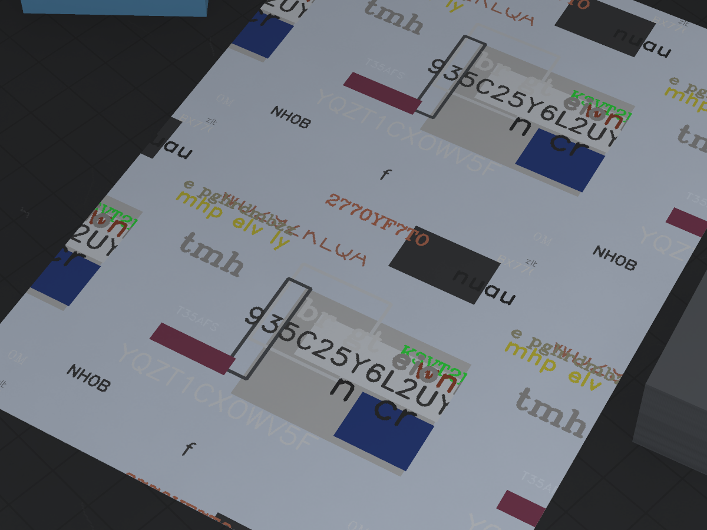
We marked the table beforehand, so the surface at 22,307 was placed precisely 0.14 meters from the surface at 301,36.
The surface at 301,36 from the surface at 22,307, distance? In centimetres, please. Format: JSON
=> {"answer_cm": 14}
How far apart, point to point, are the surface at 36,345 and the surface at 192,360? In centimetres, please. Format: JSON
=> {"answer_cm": 4.7}
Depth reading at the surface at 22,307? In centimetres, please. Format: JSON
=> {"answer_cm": 56.6}
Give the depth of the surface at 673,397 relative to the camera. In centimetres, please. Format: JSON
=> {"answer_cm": 51}
